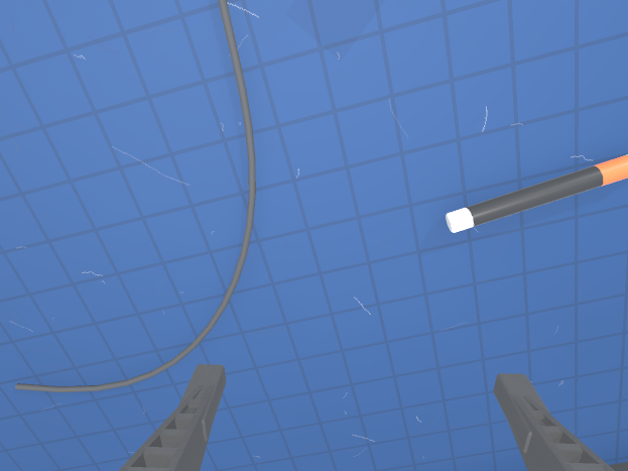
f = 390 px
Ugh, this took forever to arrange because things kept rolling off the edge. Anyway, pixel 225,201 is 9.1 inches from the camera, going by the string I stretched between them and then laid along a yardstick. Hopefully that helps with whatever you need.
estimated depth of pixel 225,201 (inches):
9.1
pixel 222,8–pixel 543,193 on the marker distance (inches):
7.6
